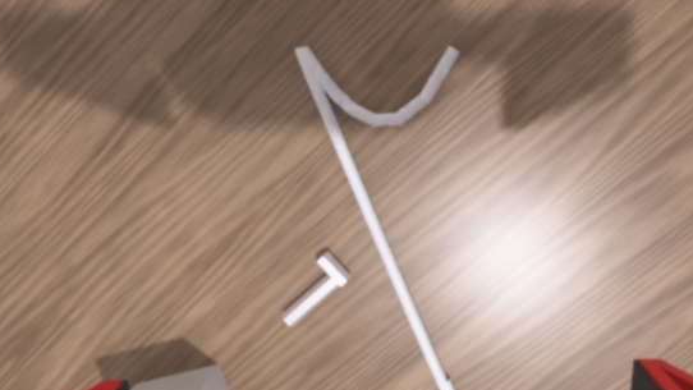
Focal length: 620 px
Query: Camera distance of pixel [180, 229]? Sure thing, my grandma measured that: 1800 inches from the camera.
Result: That 1800 inches doesn't fit this picture. I'd estimate 10.6 inches.
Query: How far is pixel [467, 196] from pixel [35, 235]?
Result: 7.4 inches
